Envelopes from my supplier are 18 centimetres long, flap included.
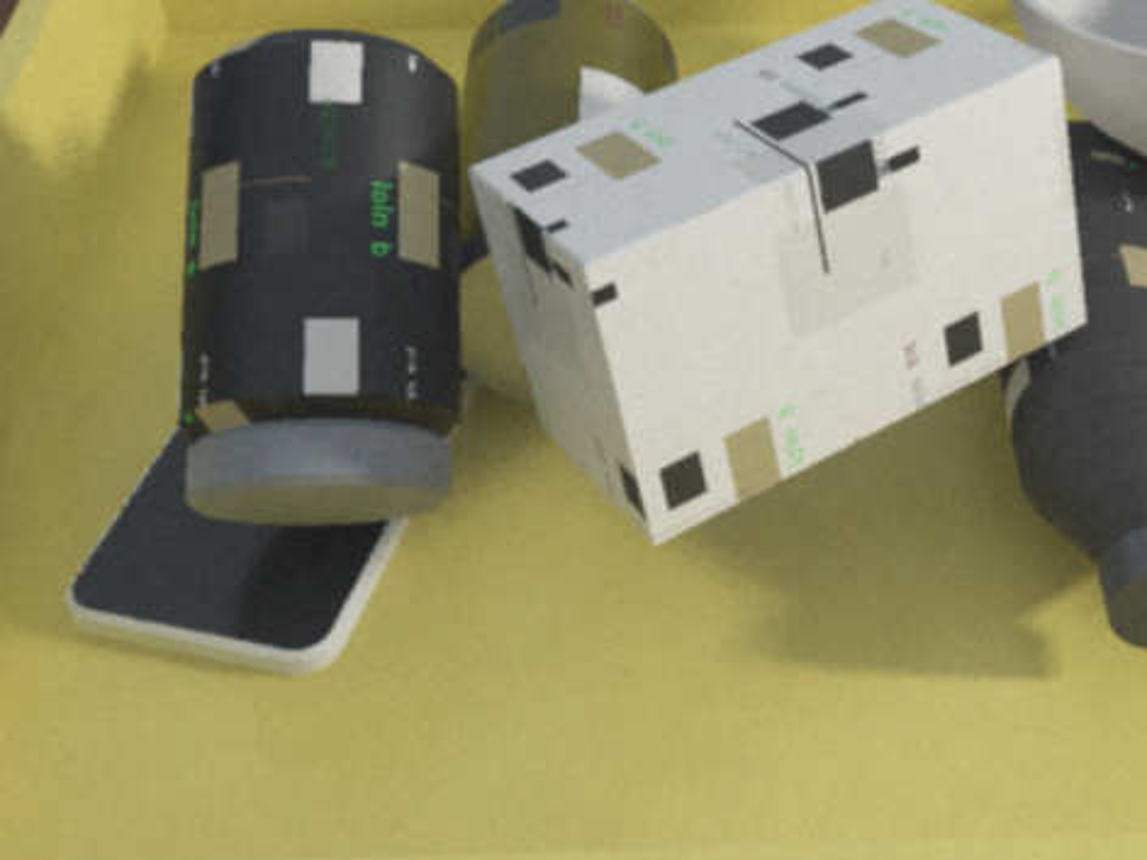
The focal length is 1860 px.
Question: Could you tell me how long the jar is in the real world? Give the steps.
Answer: Distance from the camera ~ 44.7 cm
Edge pixels: (319, 30), (319, 522)
Span in the image = 522 - 30 = 492 px
Real span = distance from the camera * span in the image / focal length = 44.7 * 492 / 1860 = 11.8 cm
